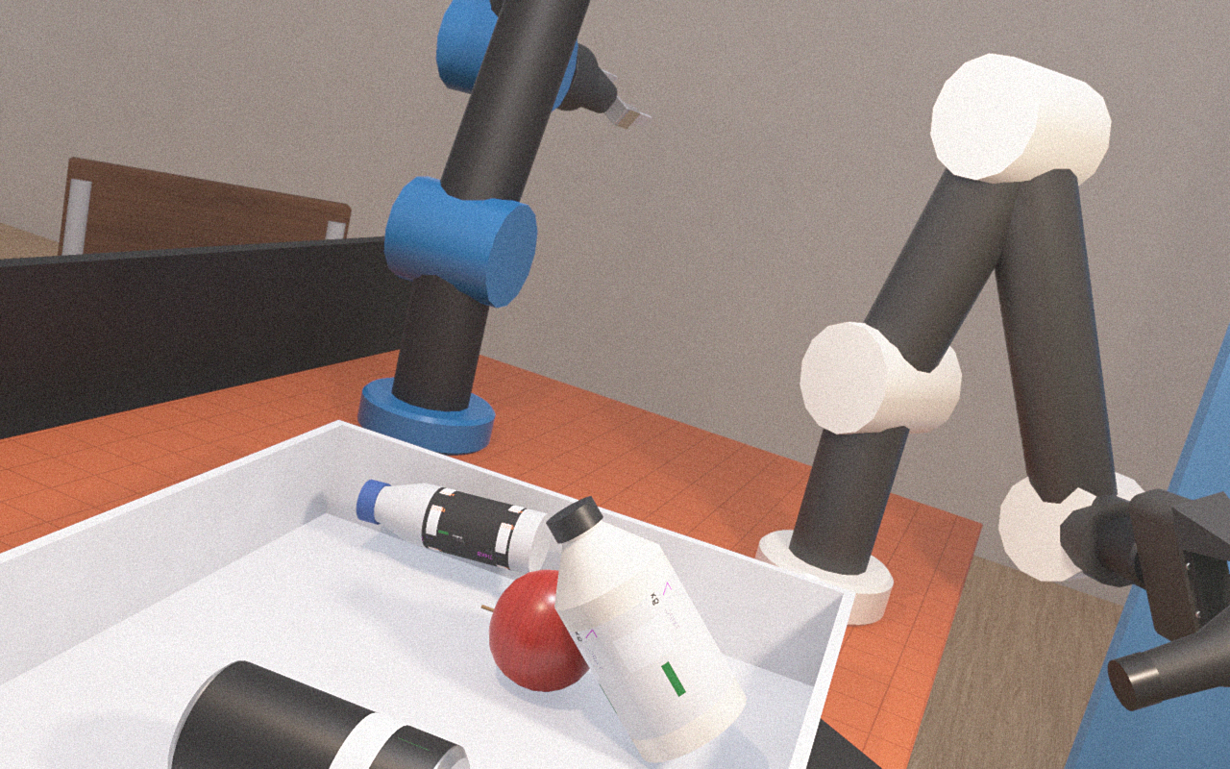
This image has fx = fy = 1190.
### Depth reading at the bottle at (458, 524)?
80.4 cm.

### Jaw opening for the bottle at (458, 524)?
4.2 cm.

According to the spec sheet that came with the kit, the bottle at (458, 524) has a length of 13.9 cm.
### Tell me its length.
13.9 cm.

